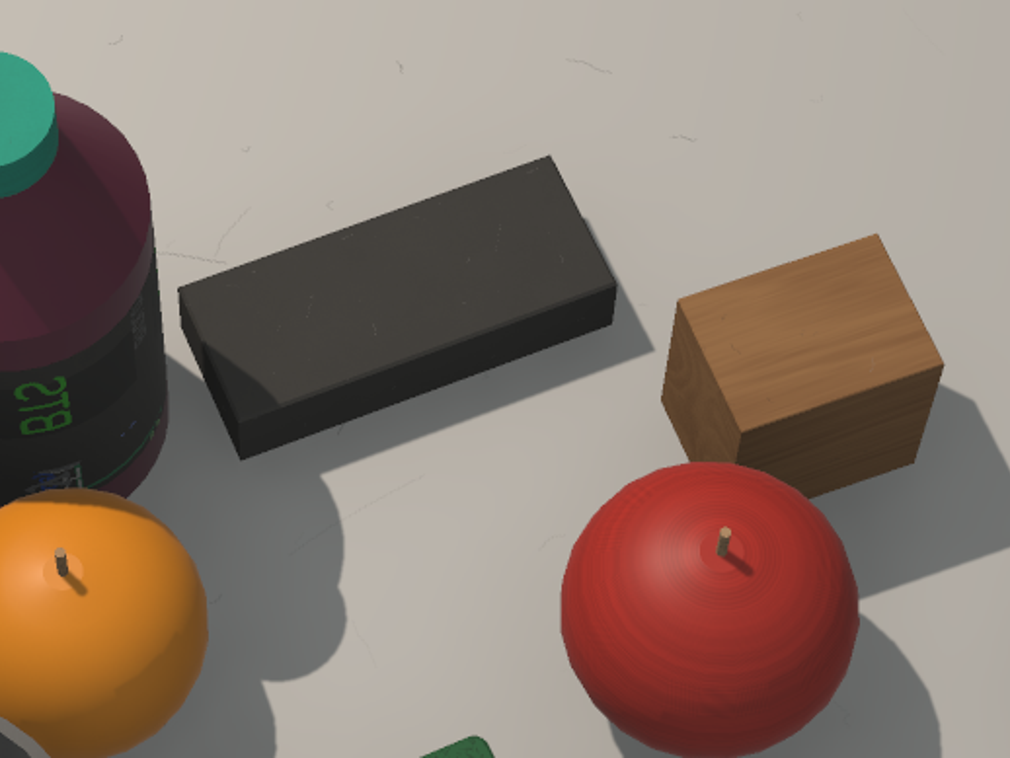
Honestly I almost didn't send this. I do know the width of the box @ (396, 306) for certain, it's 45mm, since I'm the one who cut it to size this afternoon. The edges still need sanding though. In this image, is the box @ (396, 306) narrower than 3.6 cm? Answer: No
